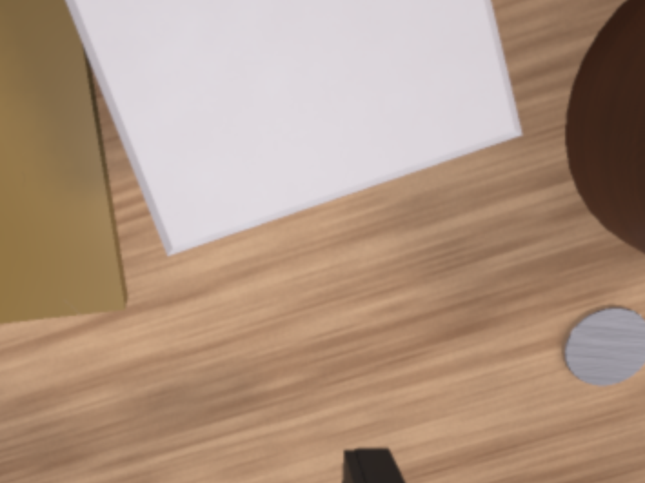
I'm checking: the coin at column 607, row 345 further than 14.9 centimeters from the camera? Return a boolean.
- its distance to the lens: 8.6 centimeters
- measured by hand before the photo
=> false
